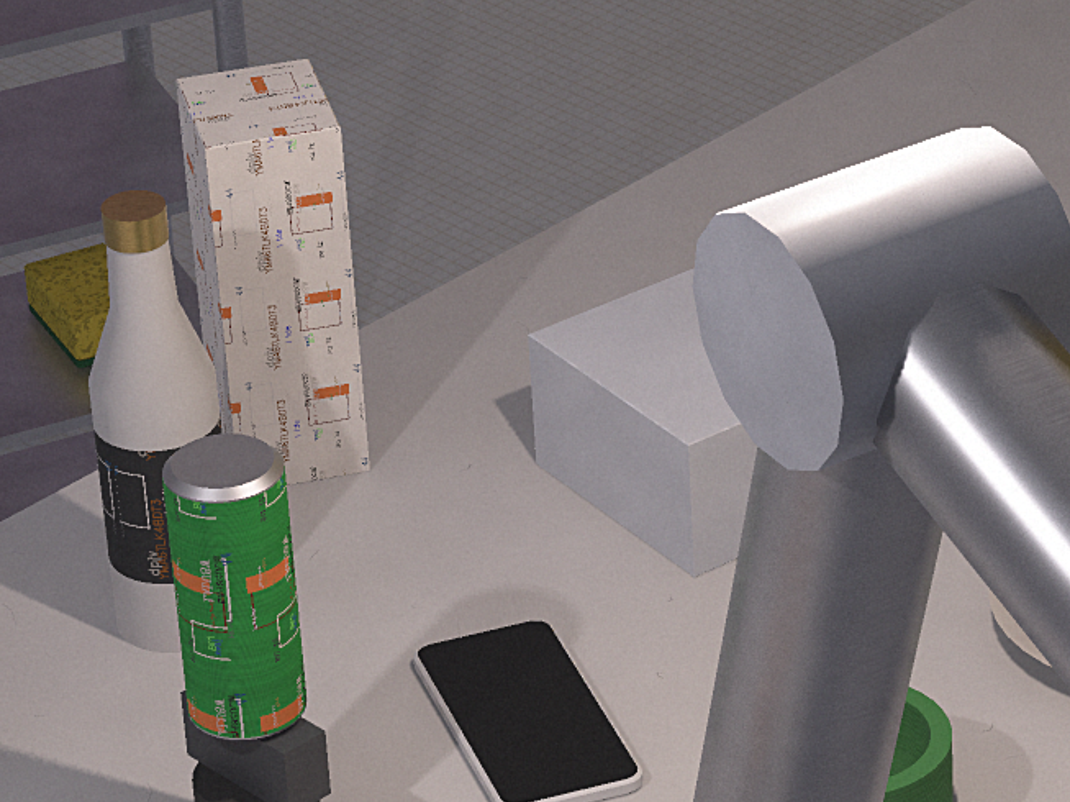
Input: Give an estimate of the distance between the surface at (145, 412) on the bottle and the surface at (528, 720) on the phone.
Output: Somewhere around 0.23 m.
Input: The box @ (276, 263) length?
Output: I'd put the box @ (276, 263) at 0.21 m.
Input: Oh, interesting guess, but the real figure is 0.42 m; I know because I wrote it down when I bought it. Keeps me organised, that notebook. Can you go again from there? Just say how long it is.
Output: It's 0.42 m, as stated.
